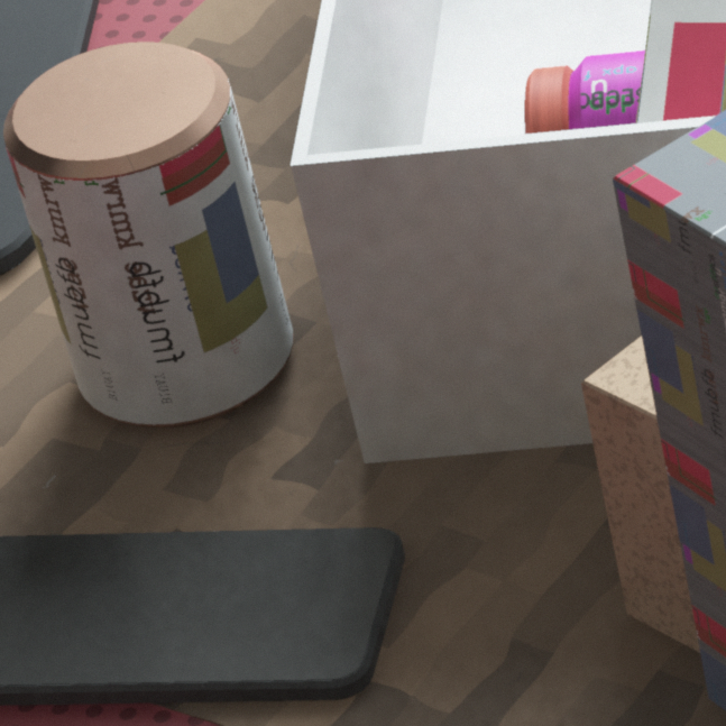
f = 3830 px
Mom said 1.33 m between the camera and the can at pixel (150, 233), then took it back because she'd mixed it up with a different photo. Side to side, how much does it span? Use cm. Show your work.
Depth ≈ 124.6 cm
Endpoints: (42, 266), (259, 204)
Size in pixels = √((259 - 42)² + (266 - 204)²) = 226 px
True size = depth · size in pixels / focal length = 124.6 · 226 / 3830 = 7.4 cm
